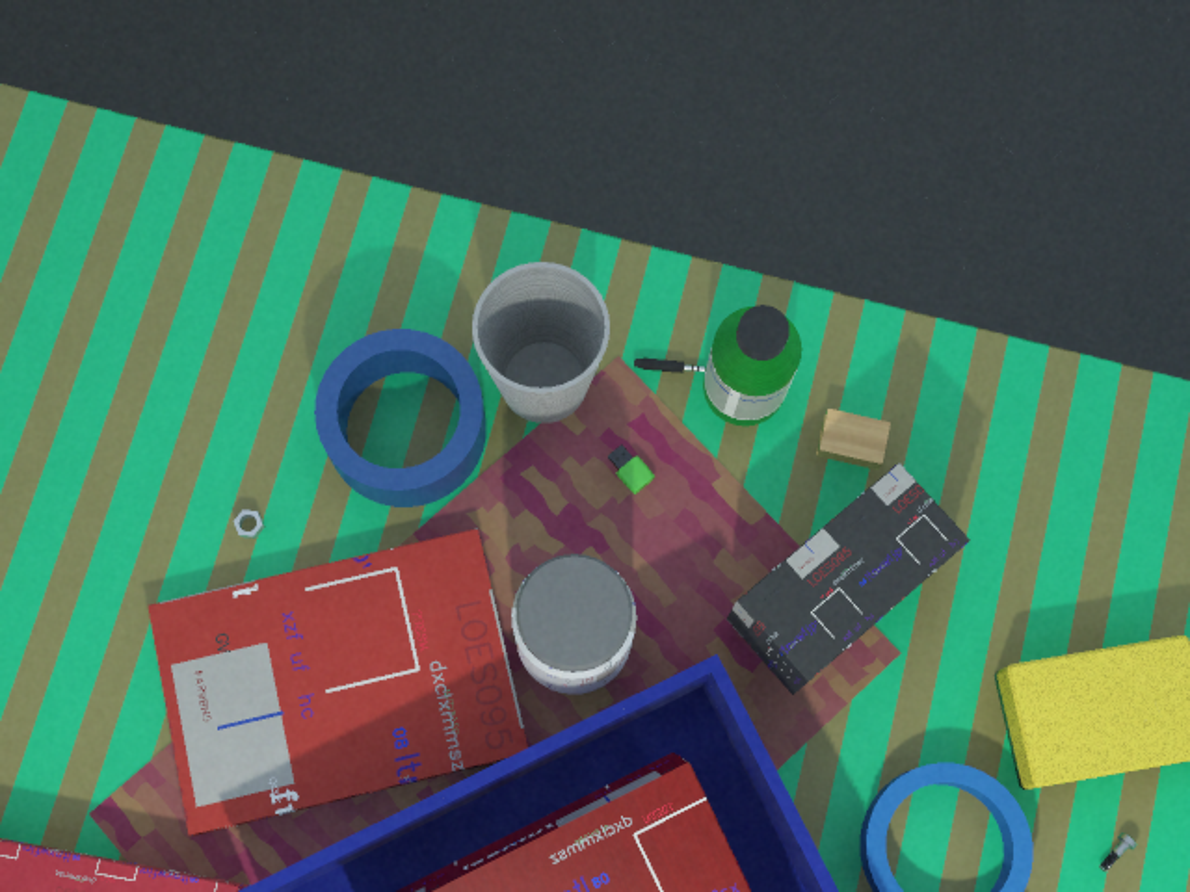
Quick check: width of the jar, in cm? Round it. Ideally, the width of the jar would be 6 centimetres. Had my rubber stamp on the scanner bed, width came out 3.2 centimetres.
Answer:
~7 centimetres
